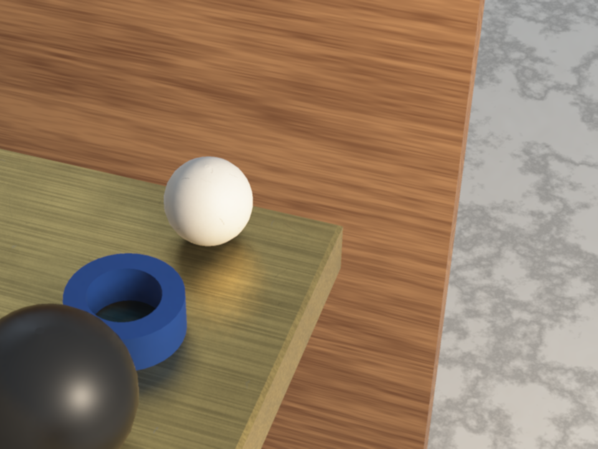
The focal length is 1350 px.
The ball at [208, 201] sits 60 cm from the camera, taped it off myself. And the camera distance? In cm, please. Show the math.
Depth = 60.0 cm, as given
There's nothing to calculate: the depth is 60.0 cm.
